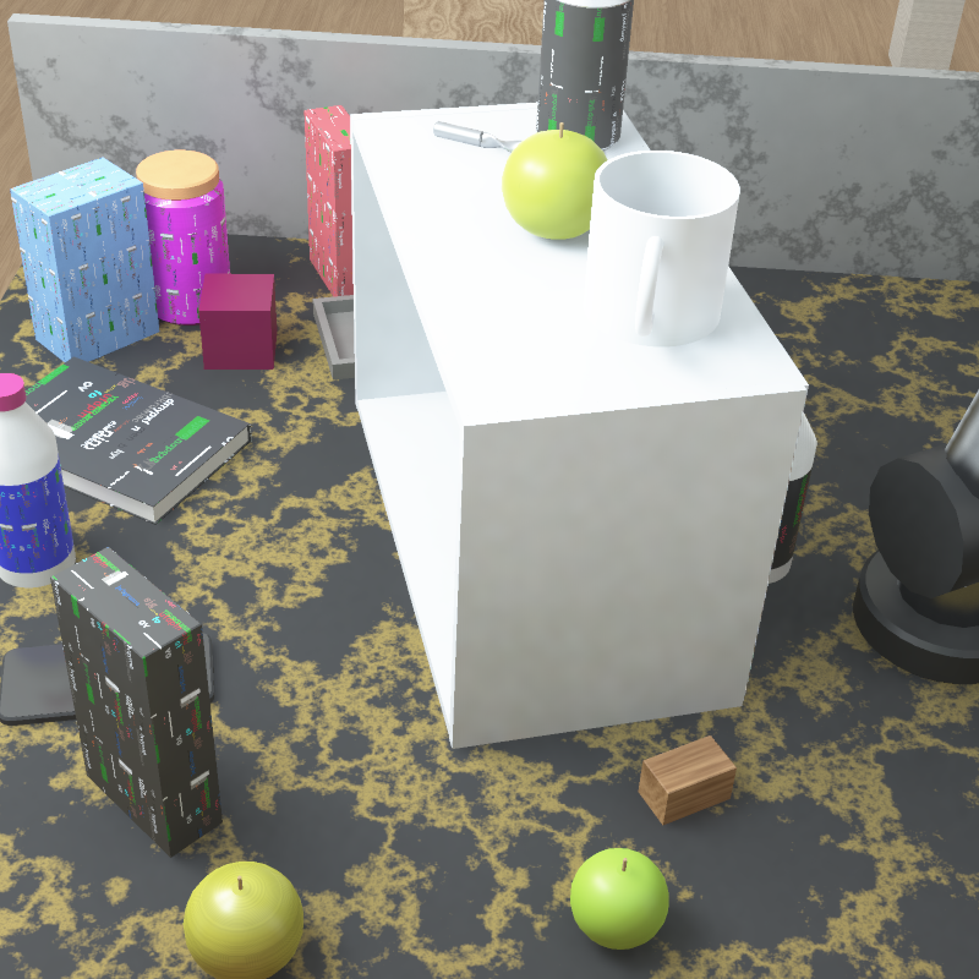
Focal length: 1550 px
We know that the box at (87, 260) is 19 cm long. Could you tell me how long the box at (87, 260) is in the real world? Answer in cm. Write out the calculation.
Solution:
Physical size ≈ 19.0 cm (given)
Answer: 19.0 cm
